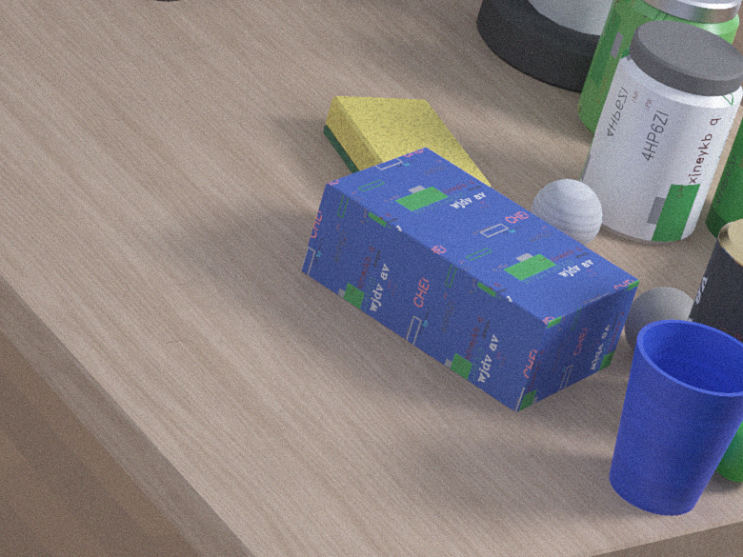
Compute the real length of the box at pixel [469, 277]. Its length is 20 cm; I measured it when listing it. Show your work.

Actual size ≈ 20.0 cm (your figure)
There's nothing to calculate: the length is 20.0 cm.
